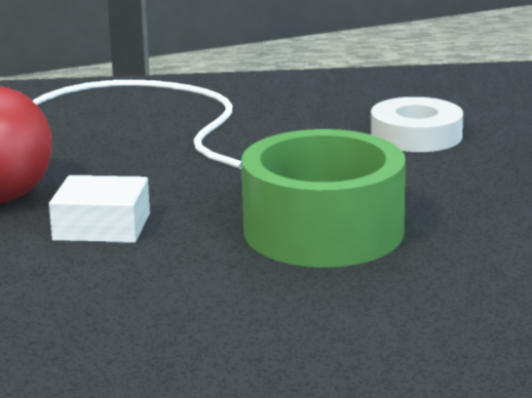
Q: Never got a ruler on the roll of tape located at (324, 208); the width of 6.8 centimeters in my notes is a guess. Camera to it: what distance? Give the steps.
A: Physical span ≈ 9.5 cm
Endpoints: (242, 197), (404, 197)
Apparent span = 404 - 242 = 162 px
Focal length ≈ 1100 px
Depth = focal length × physical span / apparent span = 1100 × 9.5 / 162 = 64.5 cm
